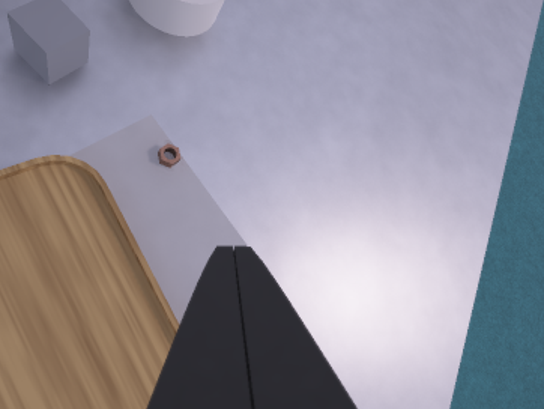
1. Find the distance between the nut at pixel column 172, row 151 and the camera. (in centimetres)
35.3
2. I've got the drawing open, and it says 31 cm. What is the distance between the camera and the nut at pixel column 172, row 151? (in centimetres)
31
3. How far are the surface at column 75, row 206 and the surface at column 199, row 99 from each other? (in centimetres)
15.2
